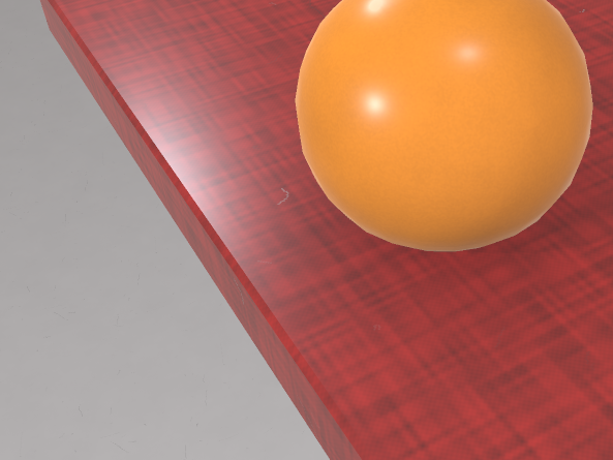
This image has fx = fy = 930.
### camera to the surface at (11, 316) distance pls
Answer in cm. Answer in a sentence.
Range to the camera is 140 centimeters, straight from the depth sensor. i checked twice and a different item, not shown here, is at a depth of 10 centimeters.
That's 140 centimeters.

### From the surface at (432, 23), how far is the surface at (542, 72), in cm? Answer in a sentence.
I get 2.6 centimeters.

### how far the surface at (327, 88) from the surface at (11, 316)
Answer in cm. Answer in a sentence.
I get 127.7 centimeters.

